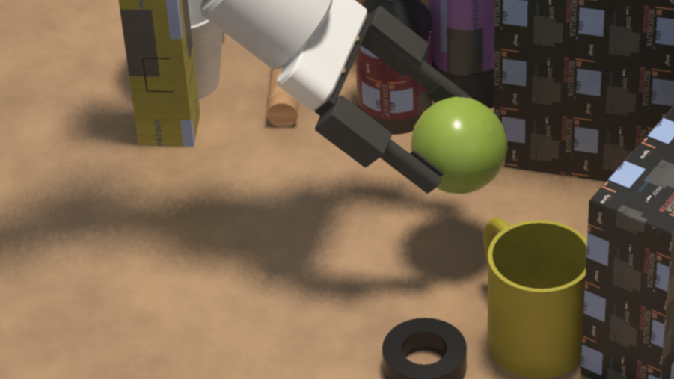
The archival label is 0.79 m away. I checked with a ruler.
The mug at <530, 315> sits 1.46 m from the camera.
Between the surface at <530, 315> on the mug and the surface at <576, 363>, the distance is 0.07 m.
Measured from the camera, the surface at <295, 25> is 1.47 m away.
